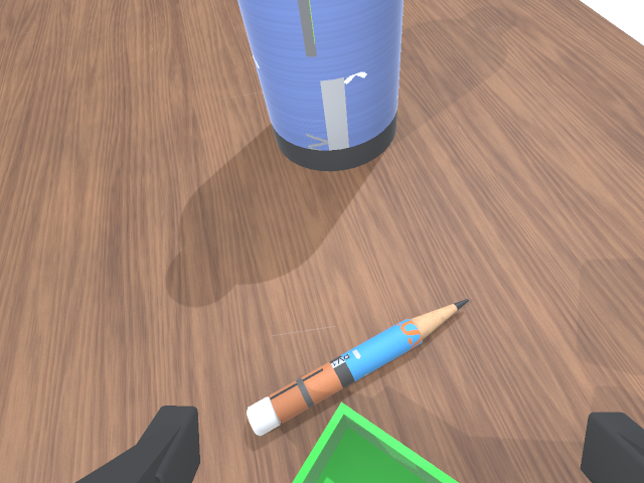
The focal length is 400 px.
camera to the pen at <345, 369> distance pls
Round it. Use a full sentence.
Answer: The depth of the pen at <345, 369> is 0.14 m.
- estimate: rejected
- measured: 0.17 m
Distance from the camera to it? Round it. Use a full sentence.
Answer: The pen at <345, 369> has a depth from the camera of 0.17 m.
